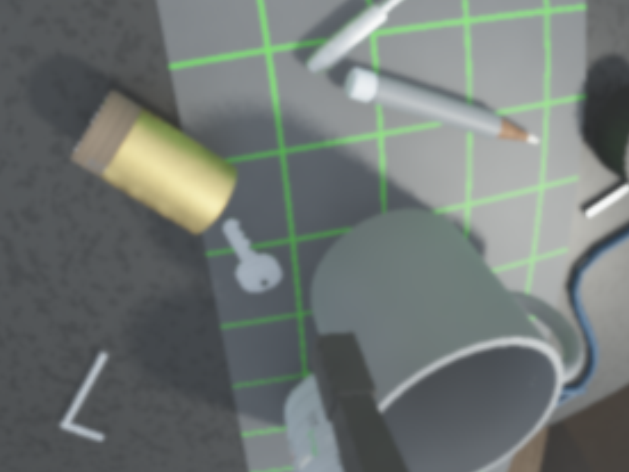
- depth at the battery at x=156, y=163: 198mm.
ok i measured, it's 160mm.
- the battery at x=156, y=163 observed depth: 160mm.
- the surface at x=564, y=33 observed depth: 195mm.
